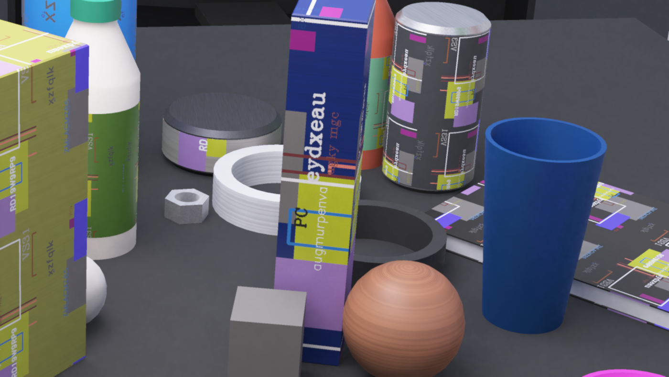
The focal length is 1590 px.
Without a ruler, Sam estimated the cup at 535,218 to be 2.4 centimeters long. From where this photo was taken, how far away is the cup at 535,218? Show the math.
True size ≈ 12.7 cm
Edge pixels: (499, 327), (551, 119)
Apparent size = √((551 - 499)² + (327 - 119)²) = 214 px
Depth = focal length · true size / apparent size = 1590 · 12.7 / 214 = 94.4 cm
